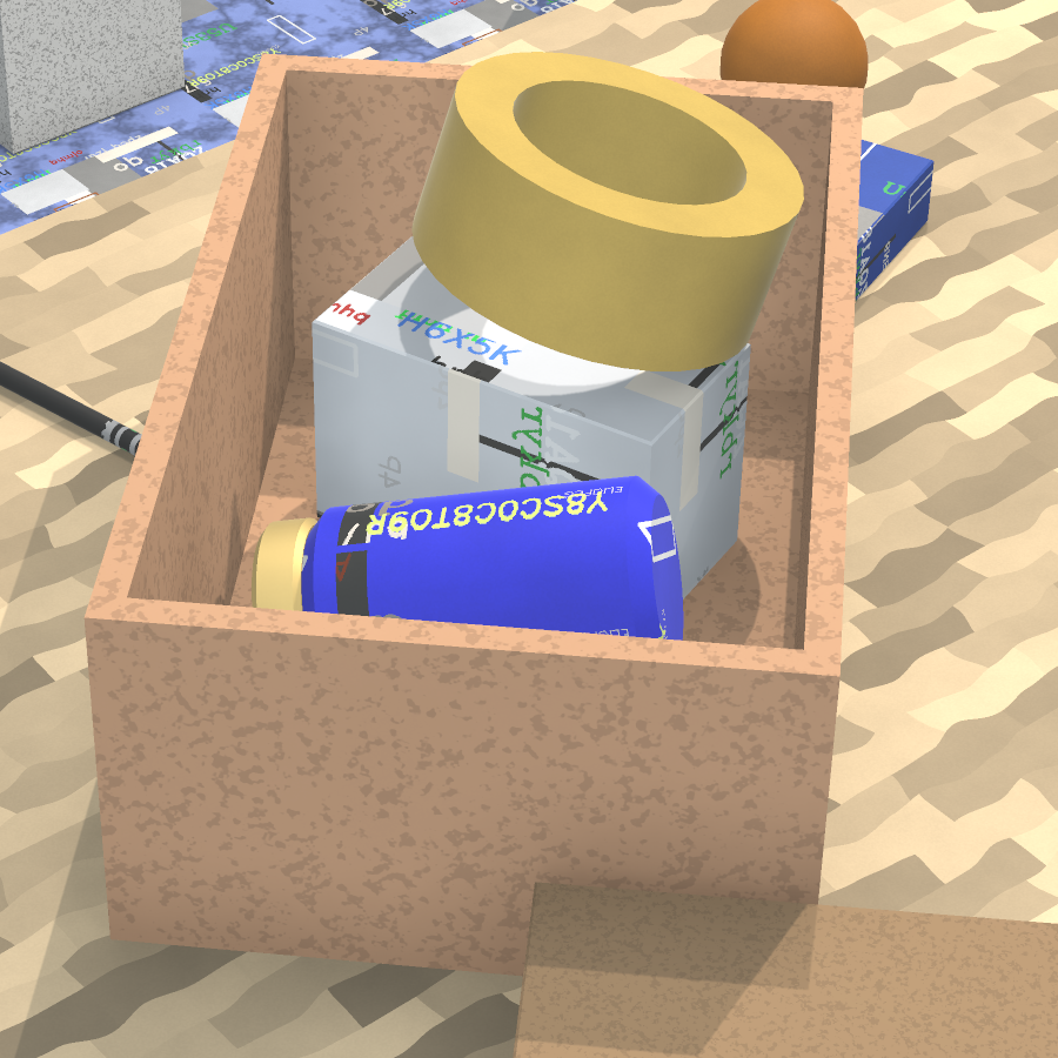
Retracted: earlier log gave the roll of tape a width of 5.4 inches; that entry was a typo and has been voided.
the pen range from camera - 46.4 inches
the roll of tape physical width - 4.3 inches
